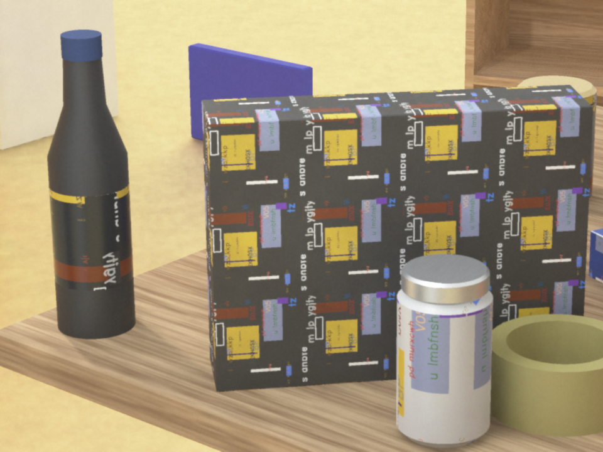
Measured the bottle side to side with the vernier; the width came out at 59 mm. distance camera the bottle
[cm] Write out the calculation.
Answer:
True span ≈ 5.9 cm (from the question)
Edge pixels: (49, 186), (128, 182)
Span in pixels = sqrt((128 - 49)^2 + (186 - 182)^2) = 79 px
Focal length ≈ 1790 px
Depth = focal length * true span / span in pixels = 1790 * 5.9 / 79 = 133.7 cm
